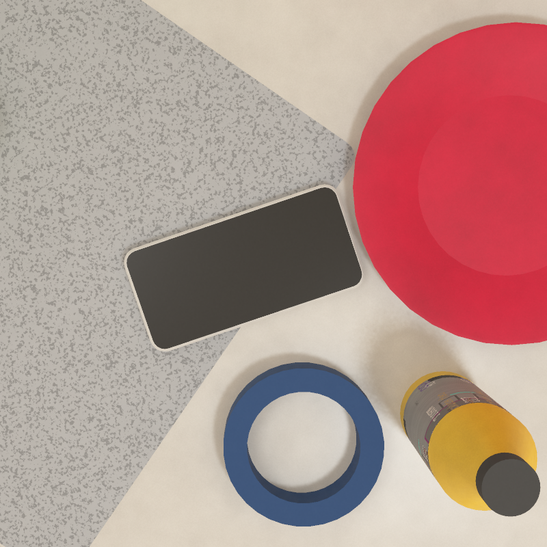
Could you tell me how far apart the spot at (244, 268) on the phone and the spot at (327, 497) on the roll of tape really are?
164 mm
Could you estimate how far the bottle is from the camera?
523 mm
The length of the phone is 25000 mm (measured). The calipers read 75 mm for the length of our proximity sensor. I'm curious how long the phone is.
About 152 mm, going by the photo. Is 25000 mm a typo?
